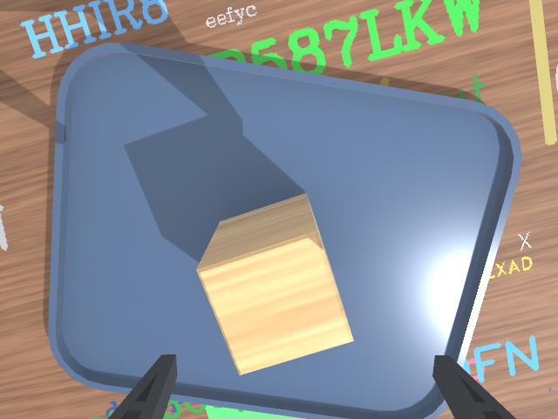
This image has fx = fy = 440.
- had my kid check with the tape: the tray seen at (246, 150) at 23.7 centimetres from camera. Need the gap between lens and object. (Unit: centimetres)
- 23.7 centimetres
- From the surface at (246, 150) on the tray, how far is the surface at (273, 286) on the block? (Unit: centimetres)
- 8.9 centimetres
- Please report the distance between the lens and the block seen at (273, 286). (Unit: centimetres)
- 17.6 centimetres
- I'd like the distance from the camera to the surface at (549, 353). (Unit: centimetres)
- 27 centimetres
